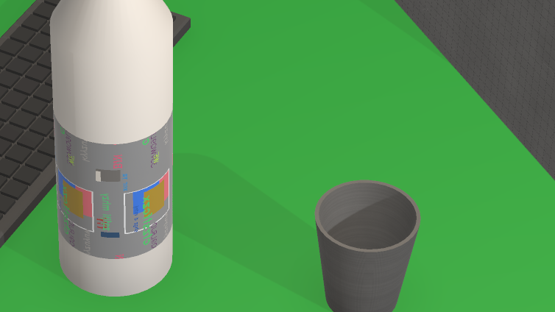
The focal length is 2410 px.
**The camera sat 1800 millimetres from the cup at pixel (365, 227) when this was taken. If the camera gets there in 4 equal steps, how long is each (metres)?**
0.45 m

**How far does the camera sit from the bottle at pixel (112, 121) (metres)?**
1.68 m

